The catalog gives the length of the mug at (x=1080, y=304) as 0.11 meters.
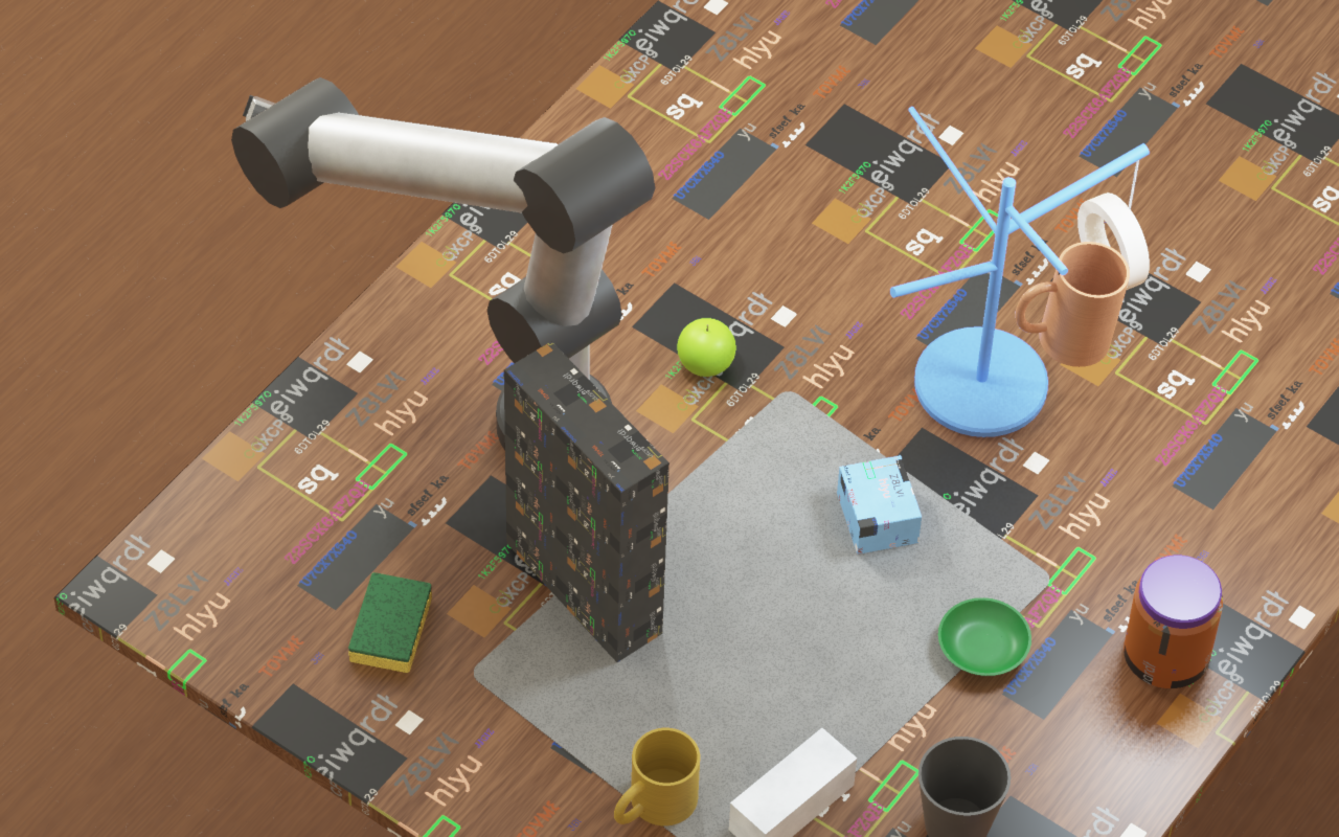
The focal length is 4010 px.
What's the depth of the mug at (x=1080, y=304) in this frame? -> about 3.55 meters
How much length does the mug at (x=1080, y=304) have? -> 0.11 meters
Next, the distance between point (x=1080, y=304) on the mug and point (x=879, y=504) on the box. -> about 0.28 meters
